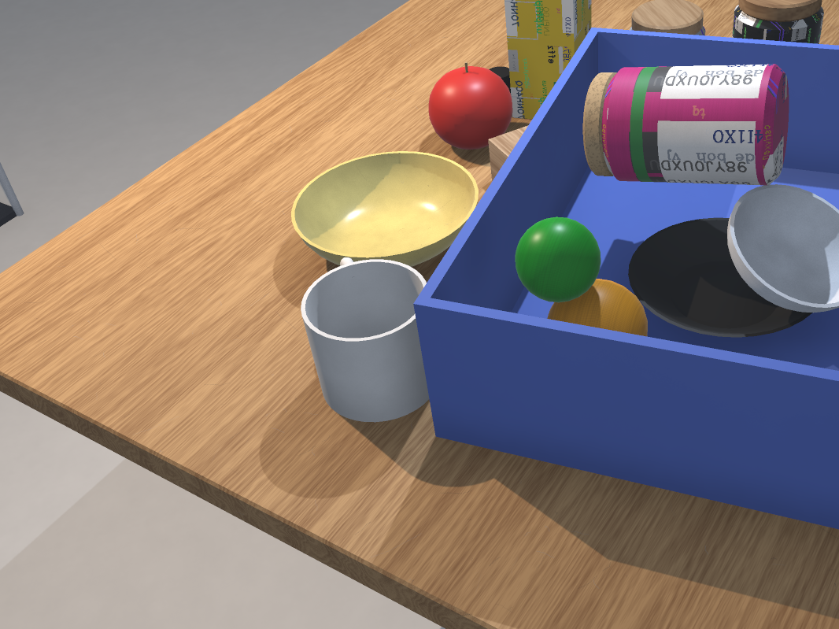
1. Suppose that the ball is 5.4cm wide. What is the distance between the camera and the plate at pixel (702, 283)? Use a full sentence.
In camera coordinates, the plate at pixel (702, 283) has a depth of 75.4cm.
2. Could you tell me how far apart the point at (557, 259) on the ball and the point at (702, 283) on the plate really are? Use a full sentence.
As the crow flies, the point at (557, 259) on the ball to the point at (702, 283) on the plate is 19cm.
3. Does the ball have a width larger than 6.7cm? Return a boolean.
False
